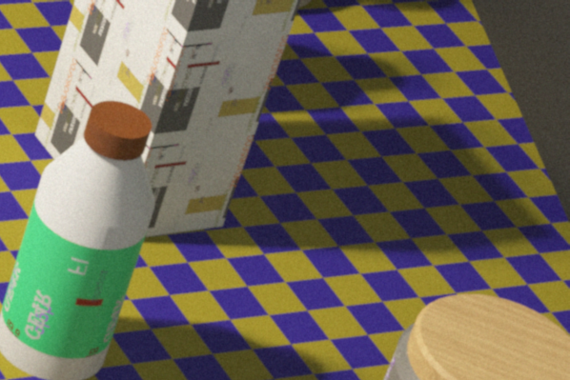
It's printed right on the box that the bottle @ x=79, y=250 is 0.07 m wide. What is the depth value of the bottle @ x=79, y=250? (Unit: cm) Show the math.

True size = 7.0 cm (from the question)
Edge pixels: (27, 222), (137, 258)
Size in pixels = sqrt((137 - 27)**2 + (258 - 222)**2) = 116 px
Focal length ~ 3250 px
Depth = focal length * true size / size in pixels = 3250 * 7.0 / 116 = 196.1 cm
